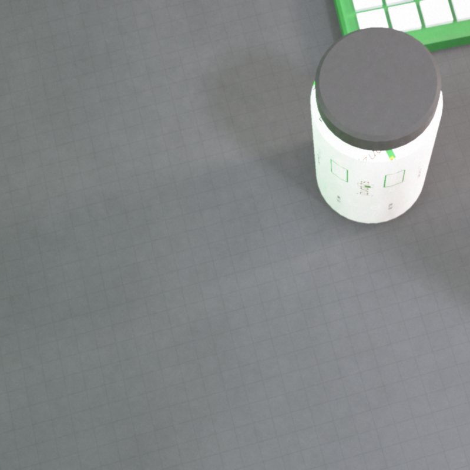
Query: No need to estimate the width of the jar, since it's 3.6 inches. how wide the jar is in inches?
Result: 3.6 inches
